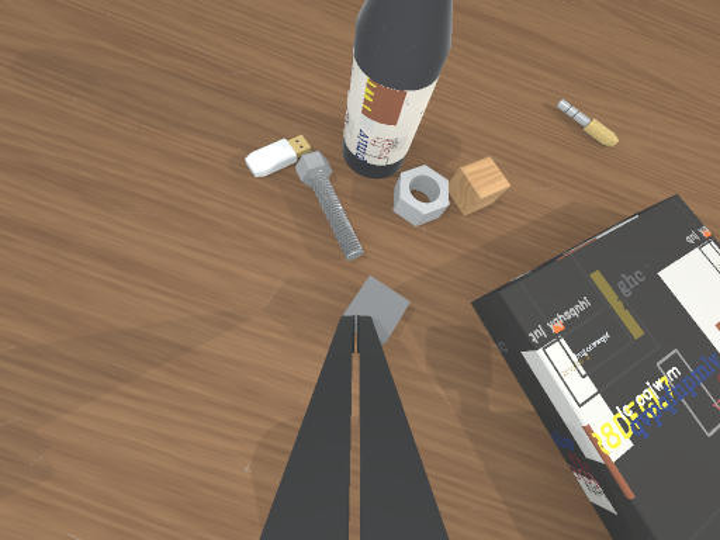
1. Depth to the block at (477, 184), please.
I'd say 0.182 m.
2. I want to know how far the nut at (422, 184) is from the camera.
Depth: 0.198 m.
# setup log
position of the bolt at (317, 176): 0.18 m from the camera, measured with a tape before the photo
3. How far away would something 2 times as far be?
It works out to 0.36 m.
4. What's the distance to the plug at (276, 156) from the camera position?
That's 0.187 m.
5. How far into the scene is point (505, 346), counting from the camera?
The camera is 0.169 m from point (505, 346).
